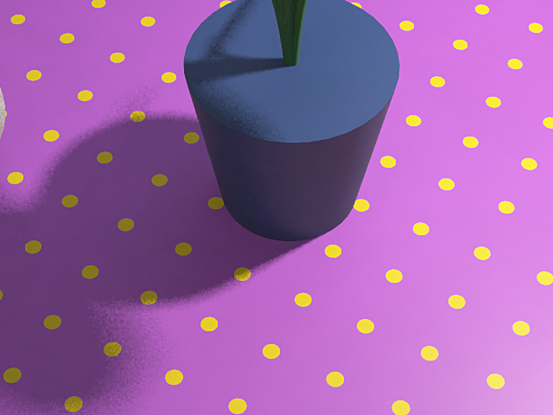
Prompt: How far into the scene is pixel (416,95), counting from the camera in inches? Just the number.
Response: 28

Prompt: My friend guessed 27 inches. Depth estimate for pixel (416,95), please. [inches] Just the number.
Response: 28

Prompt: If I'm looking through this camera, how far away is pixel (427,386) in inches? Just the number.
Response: 24

